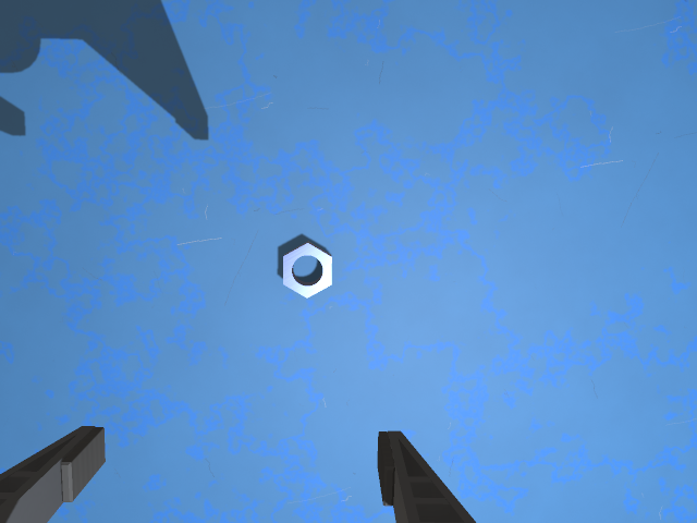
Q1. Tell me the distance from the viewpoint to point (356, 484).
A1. 15.8 inches

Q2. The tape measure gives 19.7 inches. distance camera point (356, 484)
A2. 19.7 inches

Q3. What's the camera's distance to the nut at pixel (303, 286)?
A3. 18 inches

